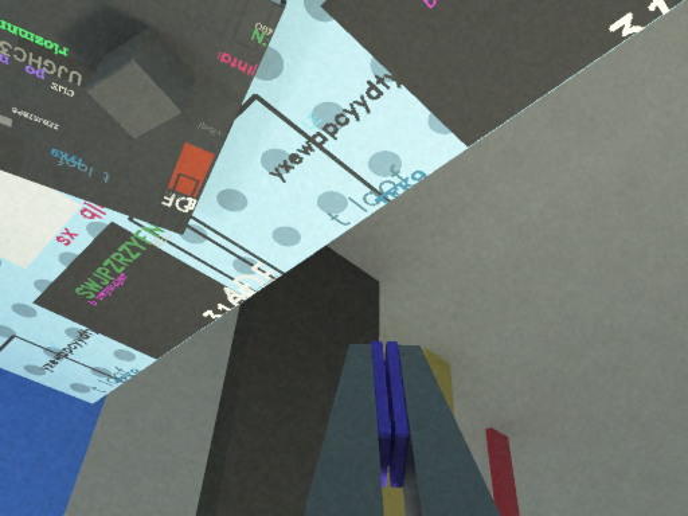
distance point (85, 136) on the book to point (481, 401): 2263 mm
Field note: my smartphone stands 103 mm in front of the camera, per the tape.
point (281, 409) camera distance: 1293 mm
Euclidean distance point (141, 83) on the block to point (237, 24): 52 mm
